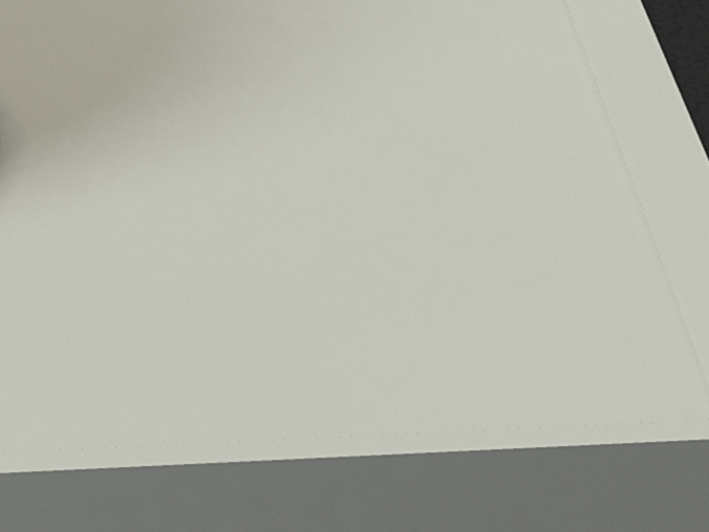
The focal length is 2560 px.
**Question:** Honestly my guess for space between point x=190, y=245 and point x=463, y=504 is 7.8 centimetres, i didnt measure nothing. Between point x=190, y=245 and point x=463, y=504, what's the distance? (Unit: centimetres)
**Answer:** Around 5.9 centimetres

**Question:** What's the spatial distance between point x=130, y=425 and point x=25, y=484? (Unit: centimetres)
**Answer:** Around 1.5 centimetres

